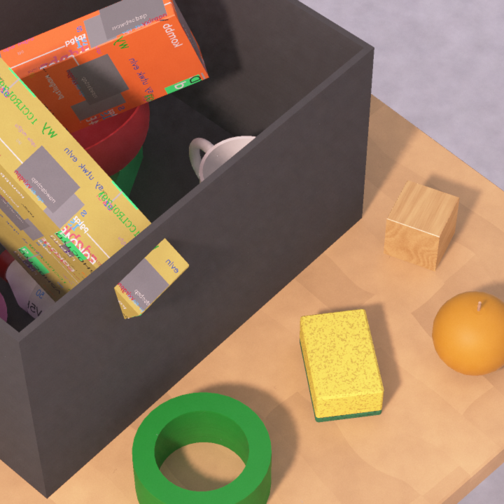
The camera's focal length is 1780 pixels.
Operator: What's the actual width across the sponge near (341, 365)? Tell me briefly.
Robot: Roughly 0.06 m.
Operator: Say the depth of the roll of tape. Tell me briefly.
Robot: Somewhere near 1.46 m.
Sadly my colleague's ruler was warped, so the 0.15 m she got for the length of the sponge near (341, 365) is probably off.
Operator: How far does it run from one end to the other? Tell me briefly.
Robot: I'd put the sponge near (341, 365) at 0.09 m.
